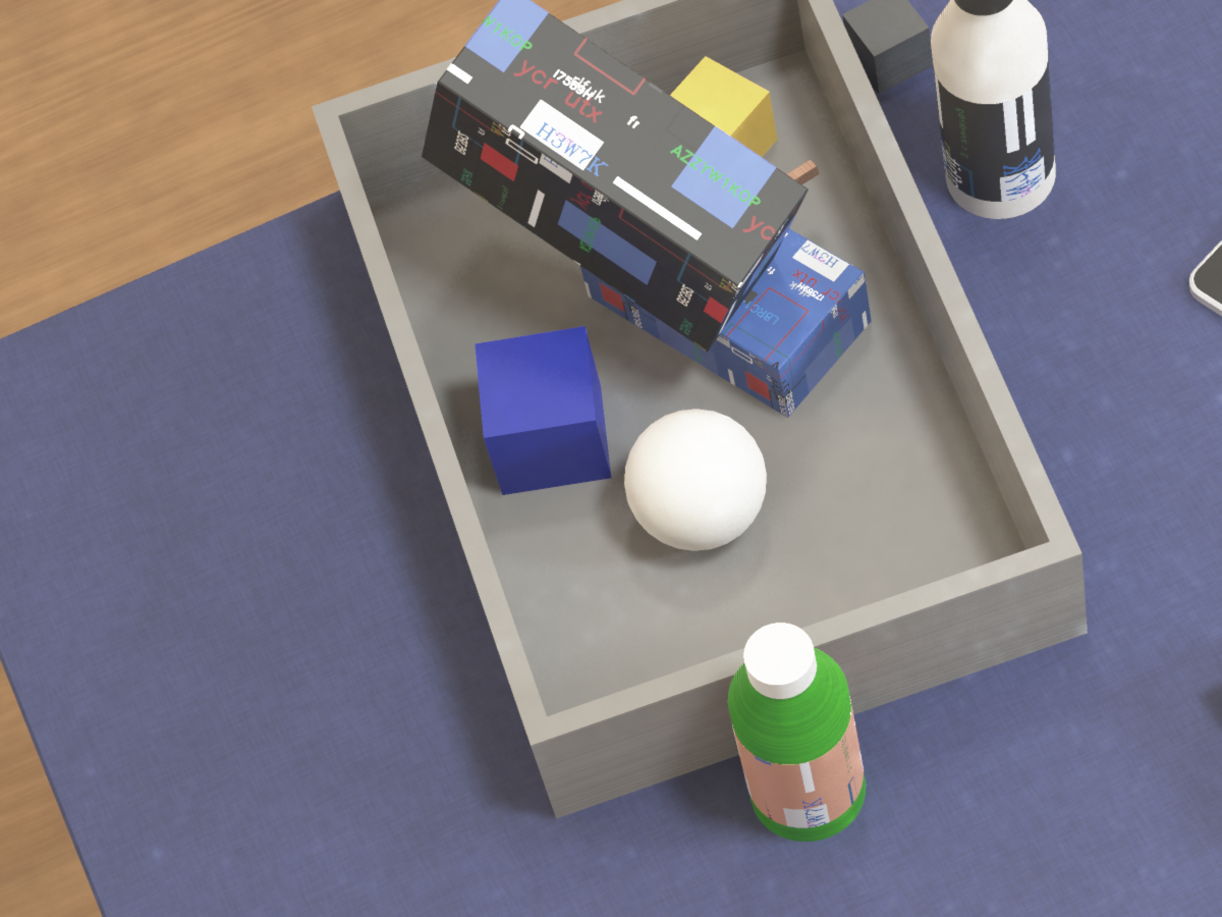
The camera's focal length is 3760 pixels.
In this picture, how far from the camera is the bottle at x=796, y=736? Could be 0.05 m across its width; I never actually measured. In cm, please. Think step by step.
True size ~ 5.2 cm
Edges: (737, 743), (853, 720)
Size in pixels = sqrt((853 - 737)**2 + (743 - 720)**2) = 118 px
Depth = focal length * true size / size in pixels = 3760 * 5.2 / 118 = 165.7 cm
